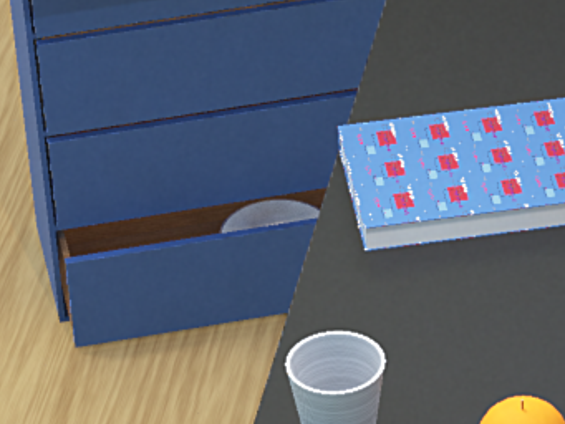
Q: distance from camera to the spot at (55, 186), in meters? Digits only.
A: 4.78
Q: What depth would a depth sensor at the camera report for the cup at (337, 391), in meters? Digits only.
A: 3.28
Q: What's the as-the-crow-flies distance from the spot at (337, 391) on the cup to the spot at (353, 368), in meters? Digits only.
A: 0.08
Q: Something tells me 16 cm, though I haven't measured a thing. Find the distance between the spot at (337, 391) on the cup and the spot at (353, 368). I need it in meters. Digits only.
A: 0.08
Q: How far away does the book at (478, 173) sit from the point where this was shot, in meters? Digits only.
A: 3.62
